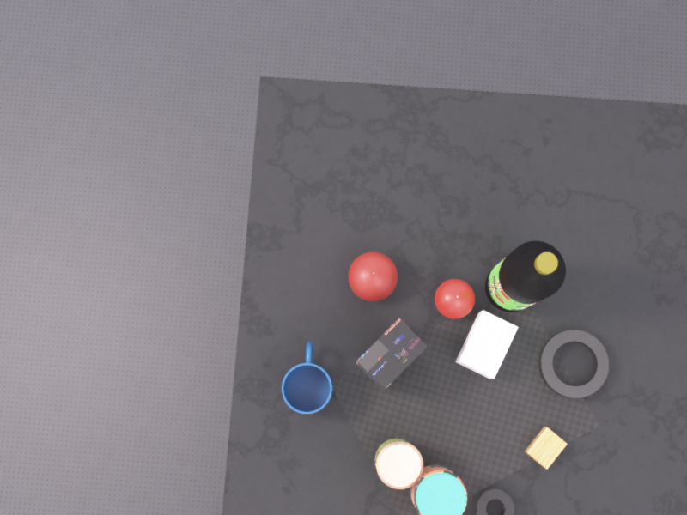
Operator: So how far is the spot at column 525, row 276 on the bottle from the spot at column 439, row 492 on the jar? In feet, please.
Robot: approx. 1.2 ft
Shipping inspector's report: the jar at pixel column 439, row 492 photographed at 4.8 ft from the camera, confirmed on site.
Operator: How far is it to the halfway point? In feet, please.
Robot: 2.4 ft
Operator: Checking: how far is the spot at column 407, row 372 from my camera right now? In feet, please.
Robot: approx. 5.3 ft
